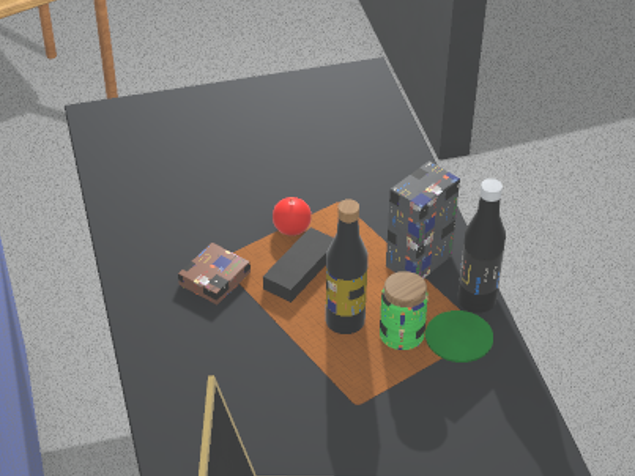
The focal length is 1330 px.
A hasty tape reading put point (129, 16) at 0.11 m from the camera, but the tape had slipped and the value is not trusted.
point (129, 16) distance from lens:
3.69 m
